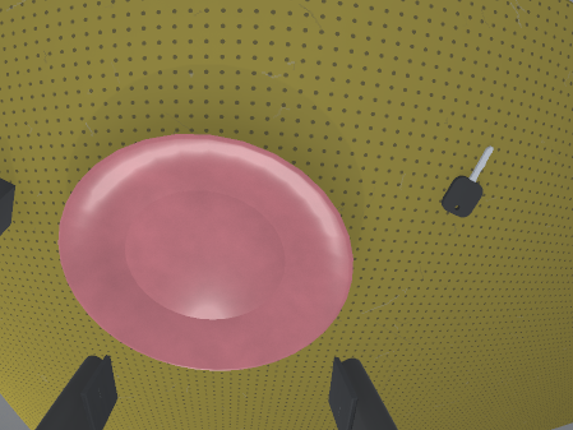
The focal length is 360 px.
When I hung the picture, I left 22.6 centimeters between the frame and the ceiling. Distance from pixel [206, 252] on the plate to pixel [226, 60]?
approx 12.5 centimeters
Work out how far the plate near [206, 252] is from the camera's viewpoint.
That's 24 centimeters.
